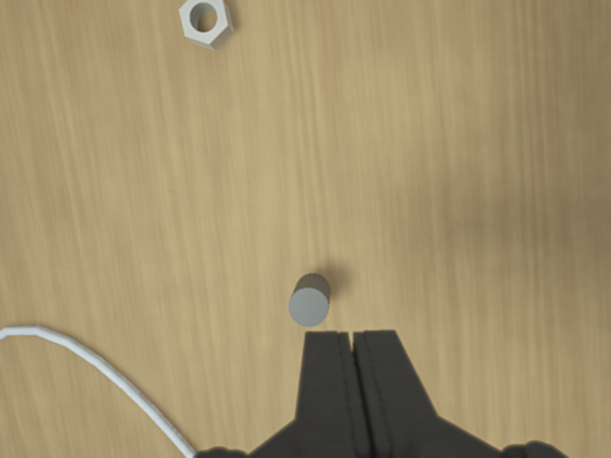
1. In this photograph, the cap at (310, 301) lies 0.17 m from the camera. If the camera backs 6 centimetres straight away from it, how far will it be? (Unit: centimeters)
23 centimetres
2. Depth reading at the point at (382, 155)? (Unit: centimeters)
approx. 18.6 centimetres
